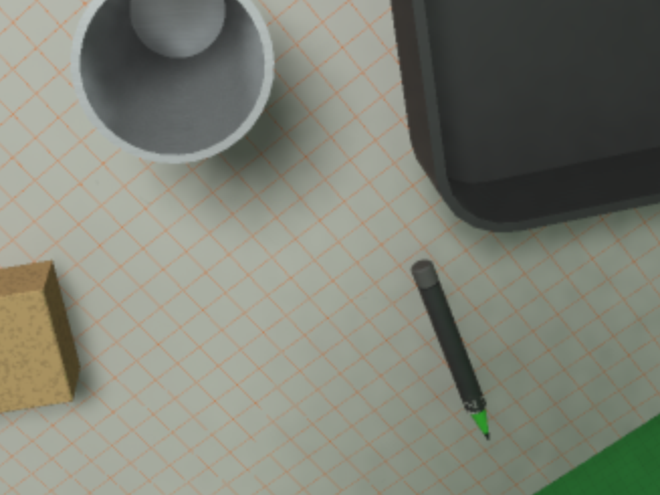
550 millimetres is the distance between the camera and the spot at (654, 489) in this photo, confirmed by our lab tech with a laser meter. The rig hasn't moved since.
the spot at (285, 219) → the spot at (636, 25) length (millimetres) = 128
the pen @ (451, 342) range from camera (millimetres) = 351
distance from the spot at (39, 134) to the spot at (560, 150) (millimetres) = 173
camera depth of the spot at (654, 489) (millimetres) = 550
